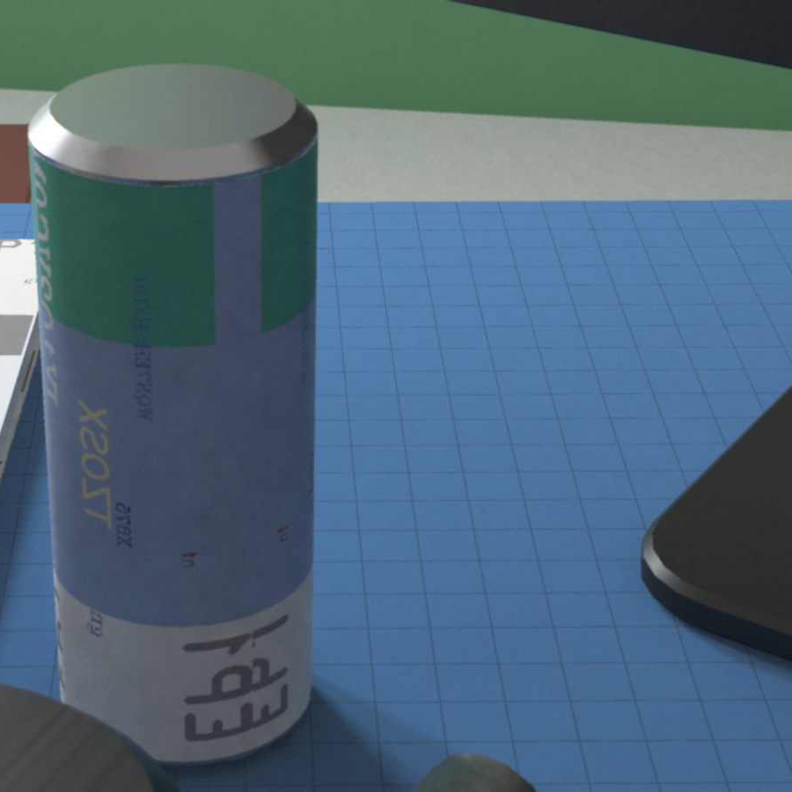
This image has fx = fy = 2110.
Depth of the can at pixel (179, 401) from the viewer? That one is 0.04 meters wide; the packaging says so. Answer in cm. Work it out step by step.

True size = 4.0 cm (given)
Edges: (45, 416), (314, 416)
Size in pixels = 314 - 45 = 269 px
Depth = focal length × true size / size in pixels = 2110 × 4.0 / 269 = 31.4 cm
